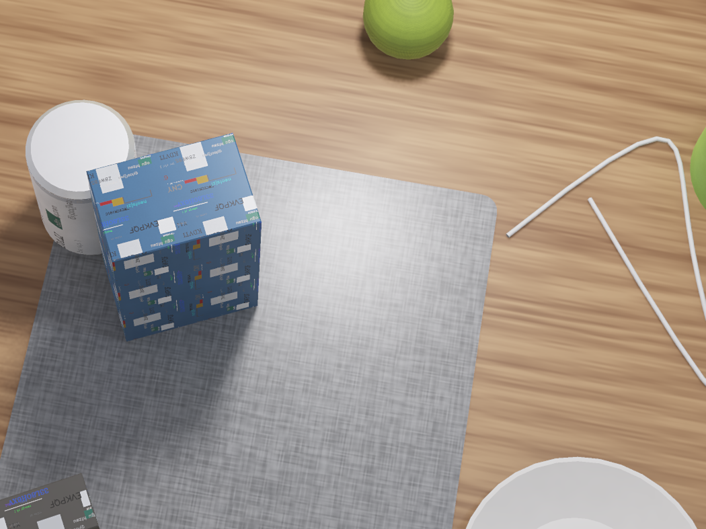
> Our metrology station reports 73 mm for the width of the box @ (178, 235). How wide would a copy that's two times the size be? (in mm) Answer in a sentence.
Going by the figure you gave, it's 146 mm.
